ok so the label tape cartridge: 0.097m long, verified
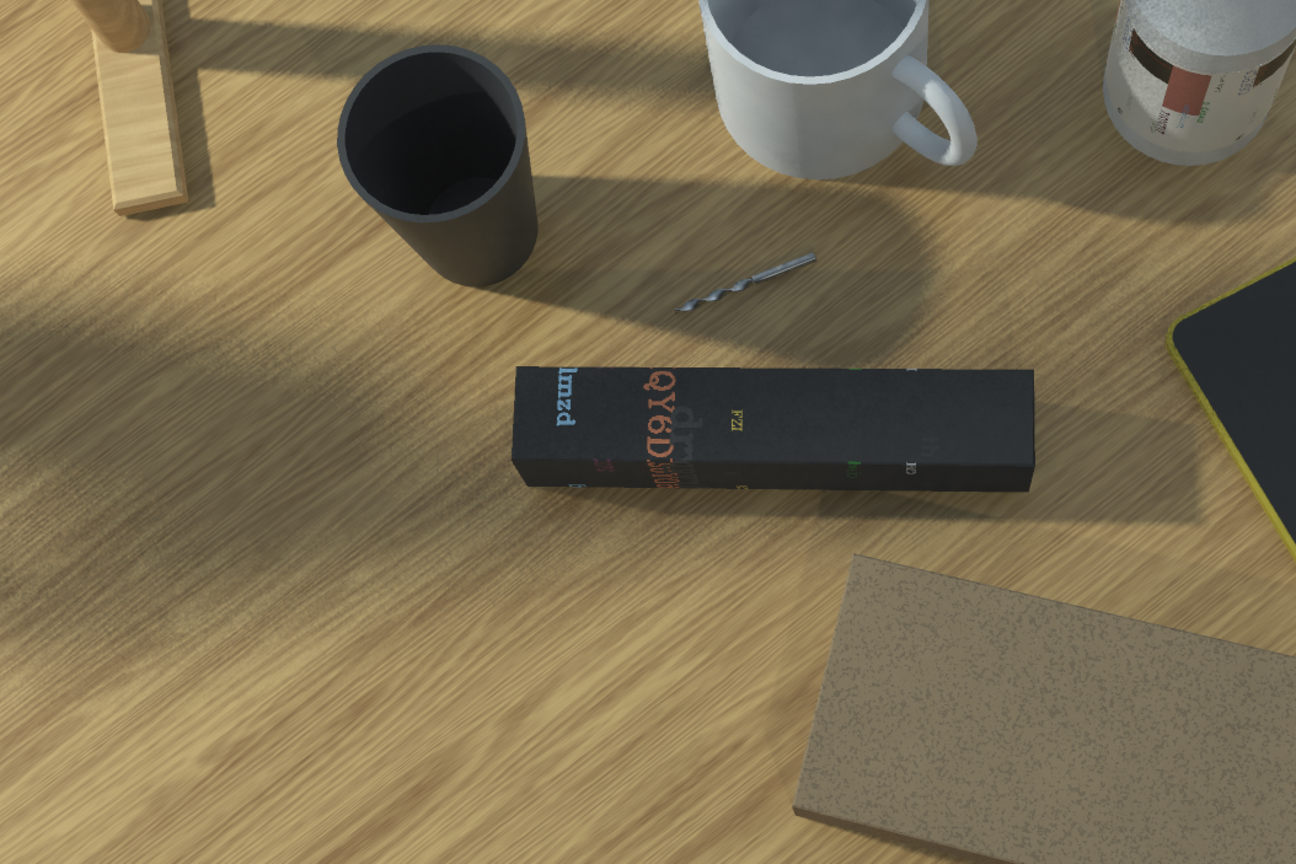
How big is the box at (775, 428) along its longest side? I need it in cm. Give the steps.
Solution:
Distance from the camera ≈ 90.3 cm
Opposite edges: (513, 424), (1034, 431)
Span in pixels = √((1034 − 513)² + (431 − 424)²) = 521 px
Focal length ≈ 2390 px
Actual span = distance from the camera × span in pixels ÷ focal length = 90.3 × 521 ÷ 2390 = 19.7 cm
